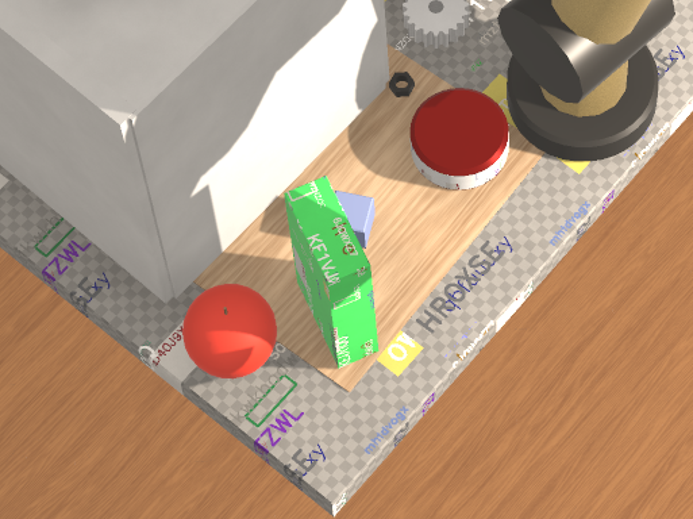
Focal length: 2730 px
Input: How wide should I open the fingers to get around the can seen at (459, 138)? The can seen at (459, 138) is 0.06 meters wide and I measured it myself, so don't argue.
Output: 0.06 meters
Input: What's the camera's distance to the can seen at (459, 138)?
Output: Around 1.68 meters
